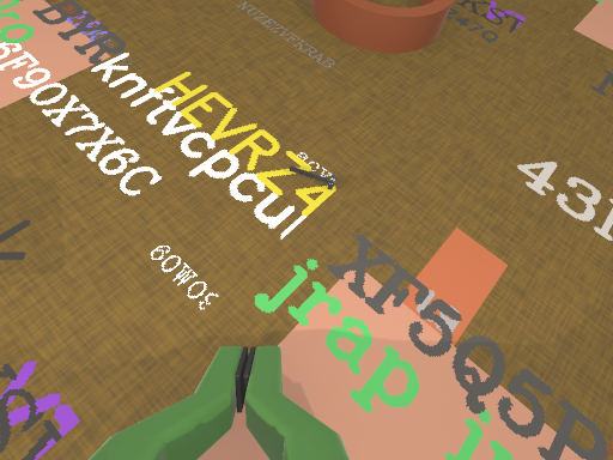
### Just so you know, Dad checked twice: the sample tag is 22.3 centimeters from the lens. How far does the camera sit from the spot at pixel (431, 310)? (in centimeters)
The spot at pixel (431, 310) sits 15.5 centimetres from the camera.

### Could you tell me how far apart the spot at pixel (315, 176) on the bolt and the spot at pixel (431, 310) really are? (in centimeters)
The segment joining the spot at pixel (315, 176) on the bolt and the spot at pixel (431, 310) has a length of 8.1 centimetres.

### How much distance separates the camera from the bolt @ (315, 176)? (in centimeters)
The distance from the camera to the bolt @ (315, 176) is 17.7 centimetres.

